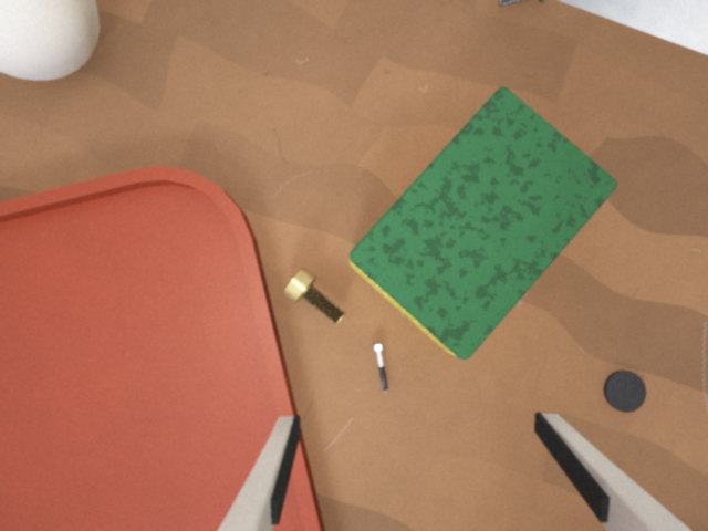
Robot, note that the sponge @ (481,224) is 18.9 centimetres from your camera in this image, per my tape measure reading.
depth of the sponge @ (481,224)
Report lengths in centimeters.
18.9
